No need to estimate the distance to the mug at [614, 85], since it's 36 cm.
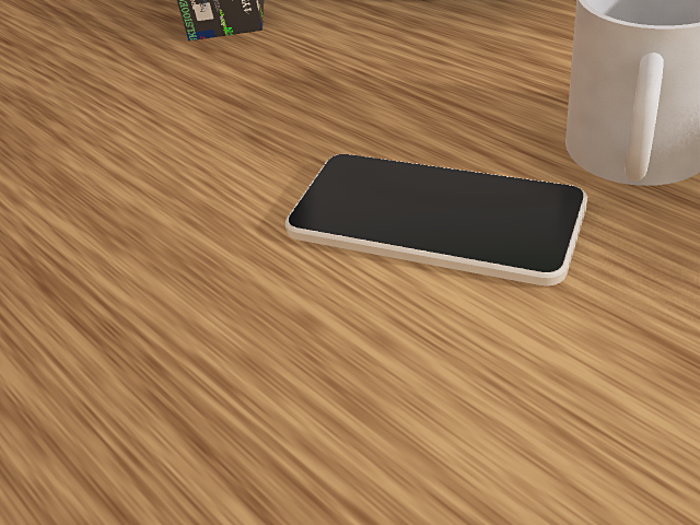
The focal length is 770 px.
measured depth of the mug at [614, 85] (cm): 36
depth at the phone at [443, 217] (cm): 38
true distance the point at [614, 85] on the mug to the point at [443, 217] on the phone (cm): 10
